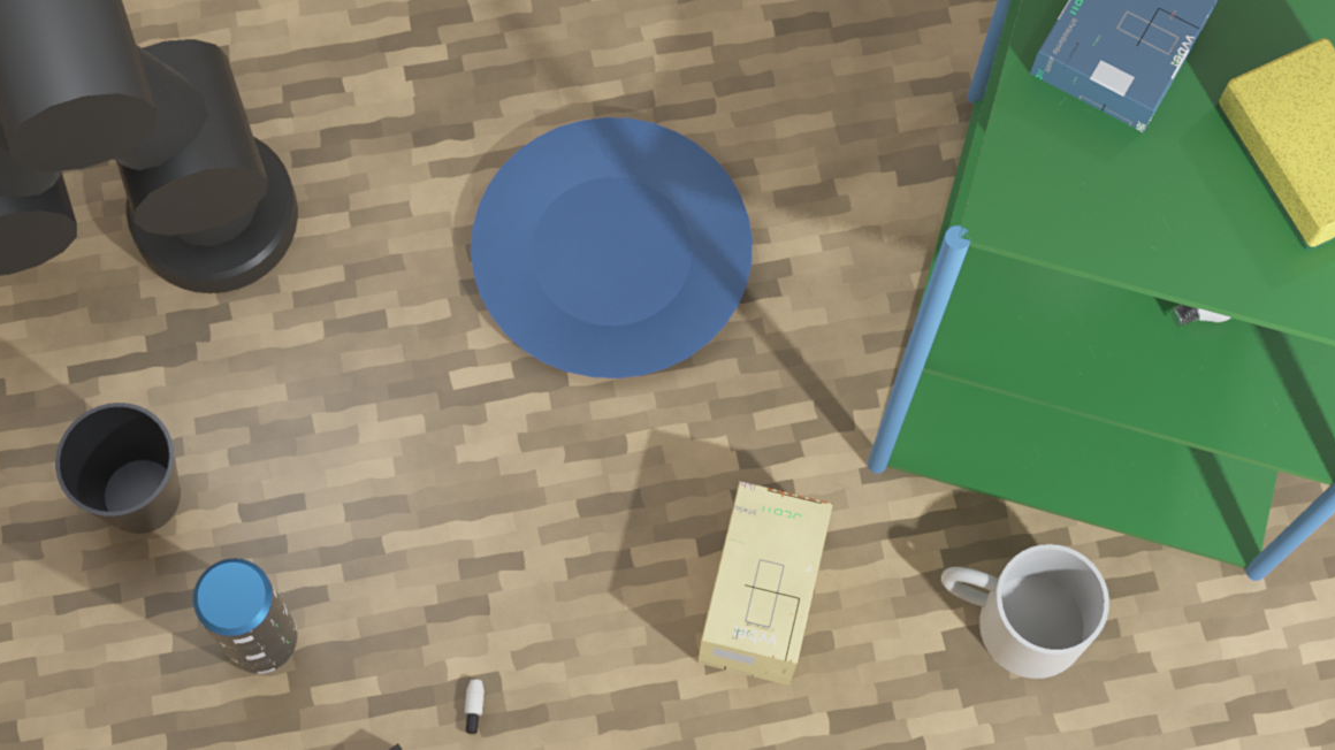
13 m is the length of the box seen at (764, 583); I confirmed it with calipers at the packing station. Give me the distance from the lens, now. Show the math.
13 m can't be right, so I'll go by the picture.
Real span: about 13.0 cm
Edges: (744, 673), (787, 493)
Span in pixels = sqrt((787 - 744)^2 + (673 - 493)^2) = 185 px
Focal length: about 2290 px
Depth = focal length * real span / span in pixels = 2290 * 13.0 / 185 = 160.9 cm
